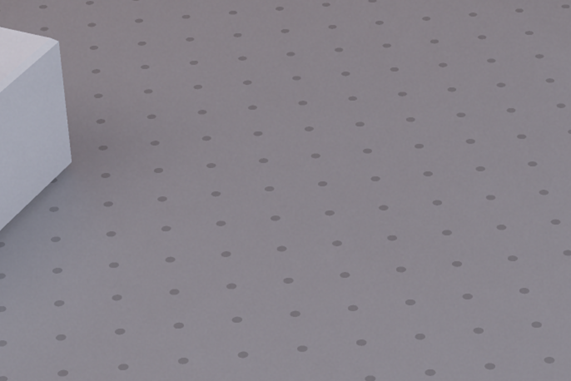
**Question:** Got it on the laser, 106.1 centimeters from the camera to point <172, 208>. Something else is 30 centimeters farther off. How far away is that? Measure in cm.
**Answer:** 136.1

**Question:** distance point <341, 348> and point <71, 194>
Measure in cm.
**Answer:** 18.5

